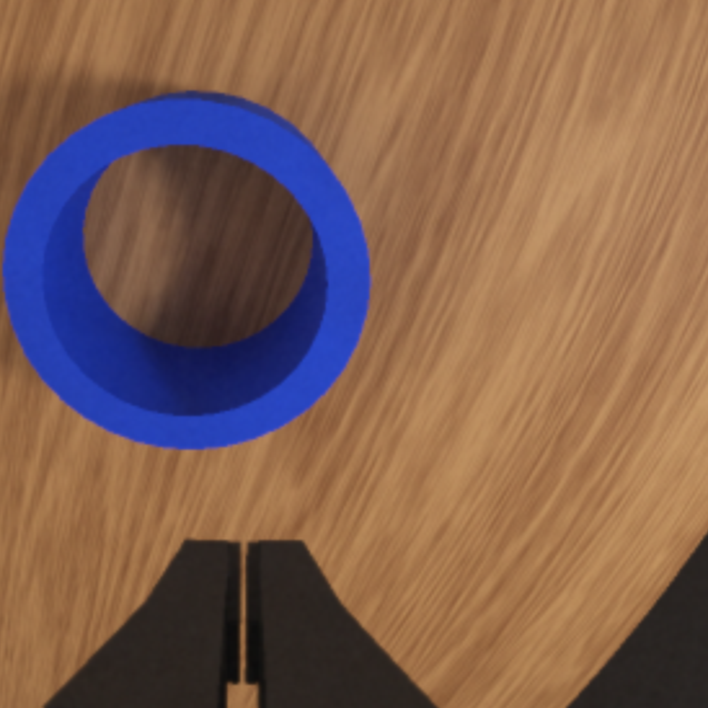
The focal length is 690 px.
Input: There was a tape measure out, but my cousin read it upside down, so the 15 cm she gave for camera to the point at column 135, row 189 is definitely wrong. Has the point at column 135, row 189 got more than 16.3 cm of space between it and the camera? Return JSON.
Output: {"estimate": true}
